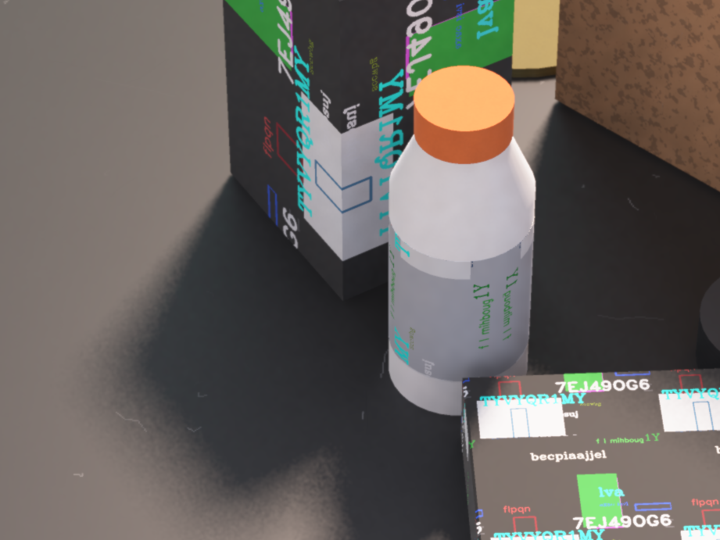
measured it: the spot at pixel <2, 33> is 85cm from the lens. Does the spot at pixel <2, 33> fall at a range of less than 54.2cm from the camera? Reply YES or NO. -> NO
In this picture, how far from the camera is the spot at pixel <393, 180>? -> around 71.3cm
